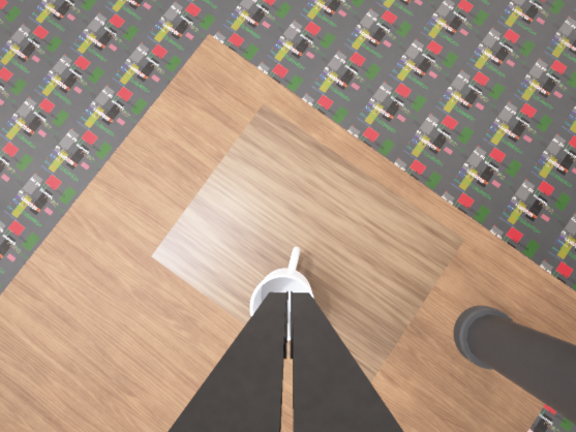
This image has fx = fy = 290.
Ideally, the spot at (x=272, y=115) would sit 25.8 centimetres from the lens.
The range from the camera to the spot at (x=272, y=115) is 48.6 centimetres.
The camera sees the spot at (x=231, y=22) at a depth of 151 centimetres.
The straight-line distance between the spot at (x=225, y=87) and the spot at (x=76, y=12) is 166.6 centimetres.
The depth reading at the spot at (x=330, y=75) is 146.7 centimetres.
